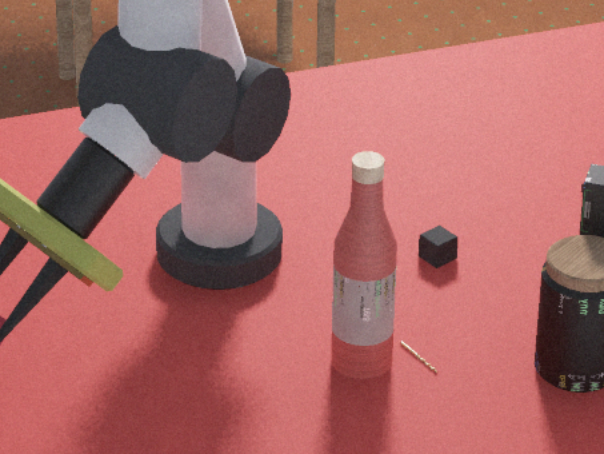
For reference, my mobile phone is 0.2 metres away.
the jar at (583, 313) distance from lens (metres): 2.33
